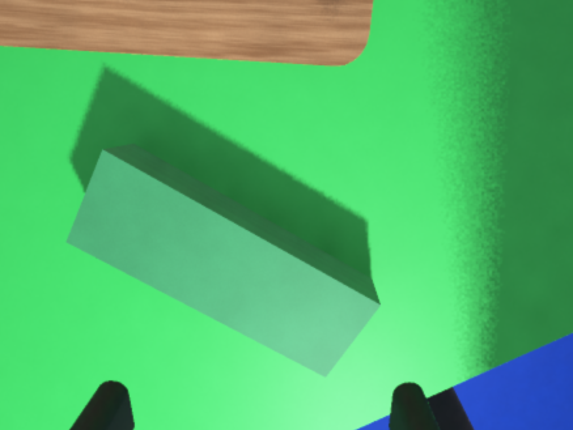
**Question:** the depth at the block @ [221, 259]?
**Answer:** 19.1 centimetres.

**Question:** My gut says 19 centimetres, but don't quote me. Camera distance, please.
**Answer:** 19.1 centimetres.

